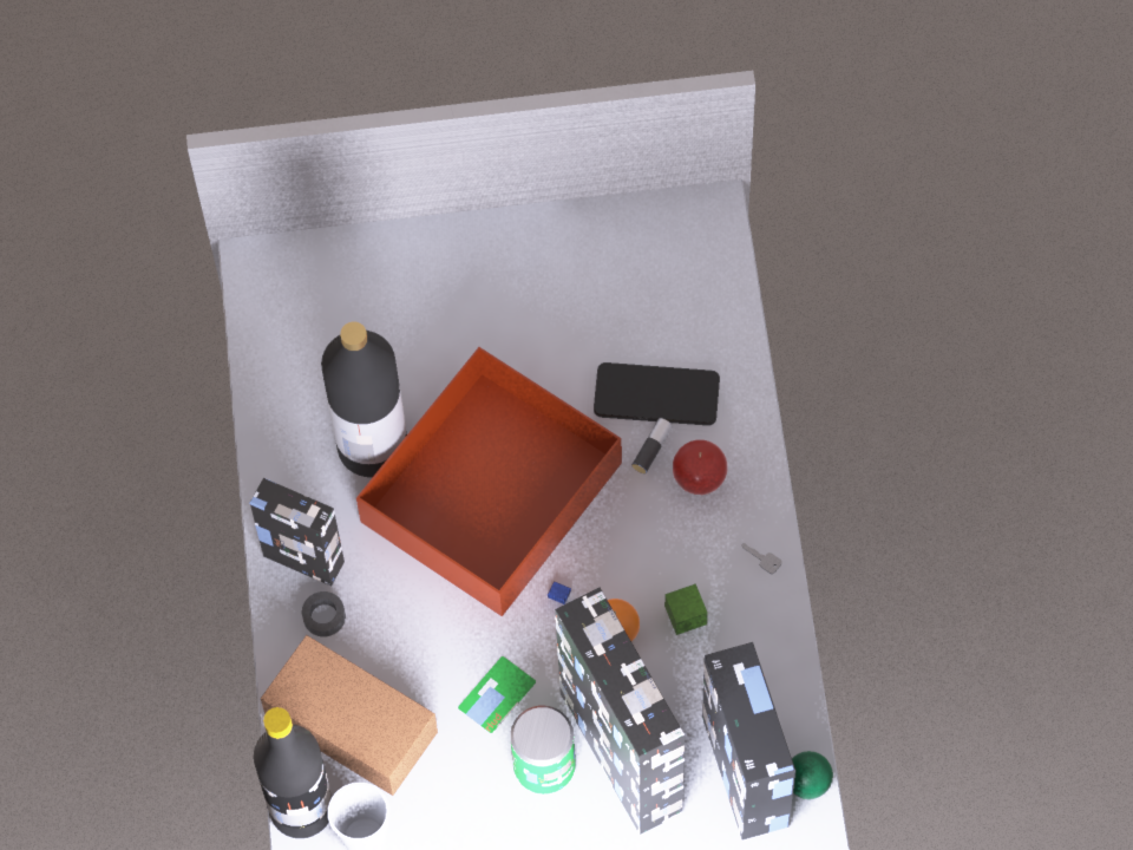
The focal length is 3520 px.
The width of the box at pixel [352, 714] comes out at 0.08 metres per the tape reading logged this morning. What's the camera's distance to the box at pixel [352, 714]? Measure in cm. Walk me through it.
Actual size = 8.0 cm (given)
Endpoints: (325, 754), (373, 677)
Size in pixels = sqrt((373 - 325)**2 + (754 - 677)**2) = 91 px
Depth = focal length * actual size / size in pixels = 3520 * 8.0 / 91 = 309.5 cm
